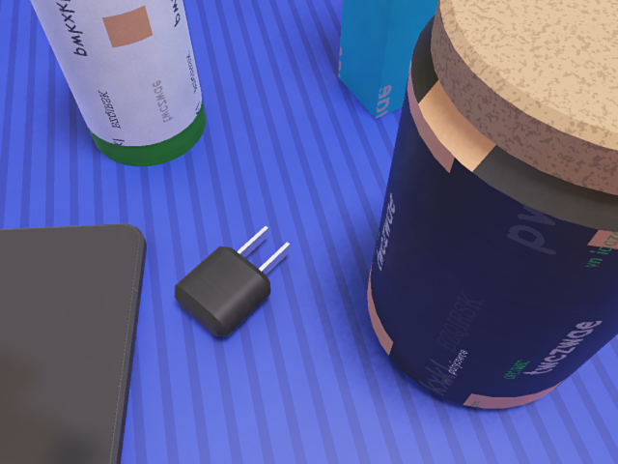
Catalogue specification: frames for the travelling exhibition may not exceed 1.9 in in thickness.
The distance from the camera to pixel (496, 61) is 4.3 in.
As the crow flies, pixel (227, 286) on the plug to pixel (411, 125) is 4.5 in.
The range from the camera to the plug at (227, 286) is 8.8 in.
